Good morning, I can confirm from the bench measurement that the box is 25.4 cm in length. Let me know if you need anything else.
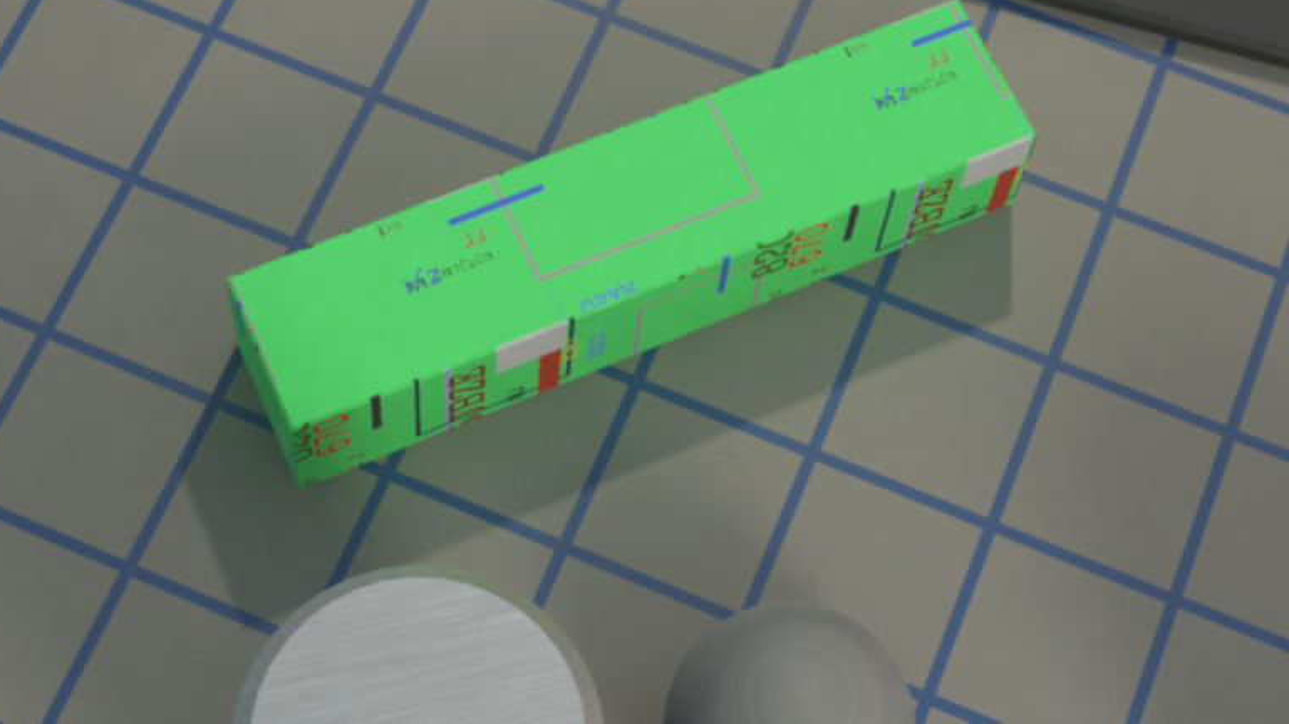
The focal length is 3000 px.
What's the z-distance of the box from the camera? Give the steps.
True size ≈ 25.4 cm (from the question)
Endpoints: (256, 386), (1006, 85)
Size in the image = √((1006 − 256)² + (386 − 85)²) = 808 px
Distance from the camera = focal length × true size / size in the image = 3000 × 25.4 / 808 = 94.3 cm
